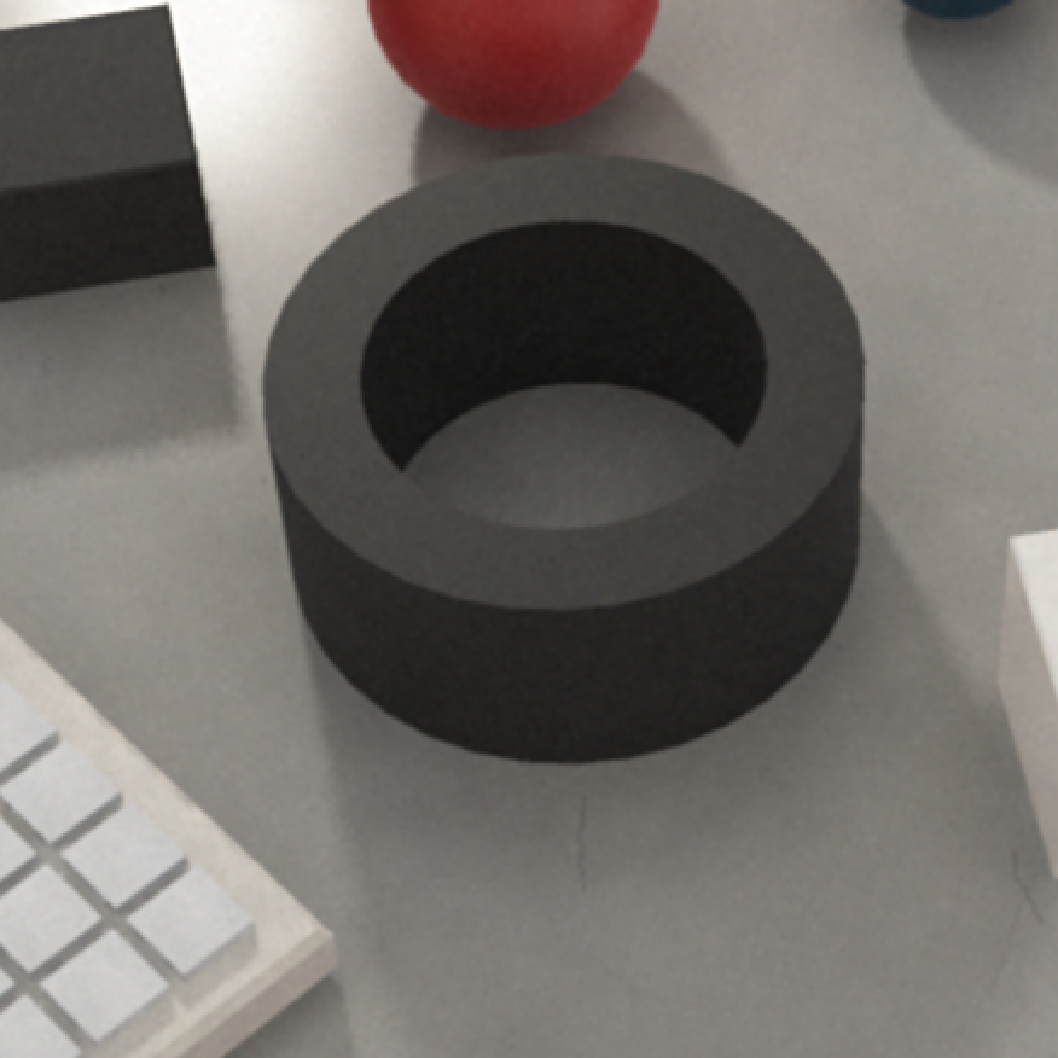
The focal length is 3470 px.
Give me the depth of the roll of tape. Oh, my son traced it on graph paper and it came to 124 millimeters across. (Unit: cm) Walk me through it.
True size = 12.4 cm (given)
Edge pixels: (271, 458), (861, 458)
Apparent size = 861 - 271 = 590 px
Distance from the camera = focal length * true size / apparent size = 3470 * 12.4 / 590 = 72.9 cm
